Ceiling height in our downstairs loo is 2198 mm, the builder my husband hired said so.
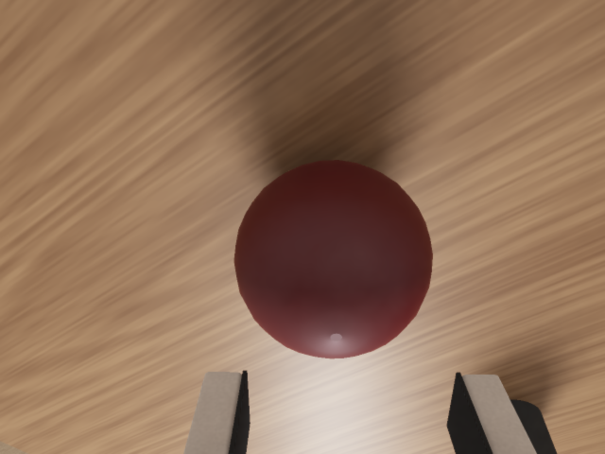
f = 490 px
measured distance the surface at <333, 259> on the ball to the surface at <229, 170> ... 59 mm
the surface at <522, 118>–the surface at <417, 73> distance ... 36 mm
